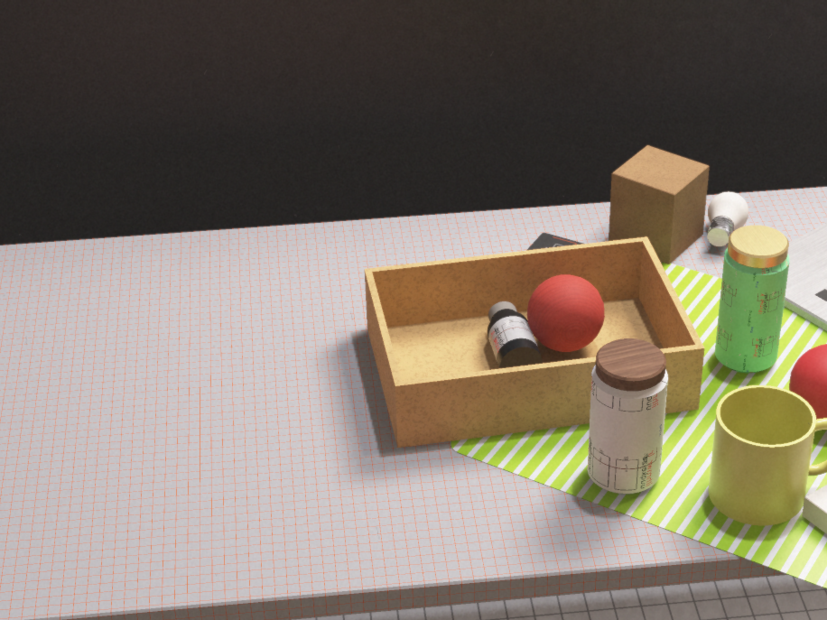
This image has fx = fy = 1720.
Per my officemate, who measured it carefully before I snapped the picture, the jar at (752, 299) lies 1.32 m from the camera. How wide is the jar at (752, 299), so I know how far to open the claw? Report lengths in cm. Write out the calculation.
Depth = 132.0 cm (as stated)
Opposite edges: (721, 295), (784, 302)
Span in the image = √((784 − 721)² + (302 − 295)²) = 63 px
Physical span = depth × span in the image ÷ focal length = 132.0 × 63 ÷ 1720 = 4.8 cm
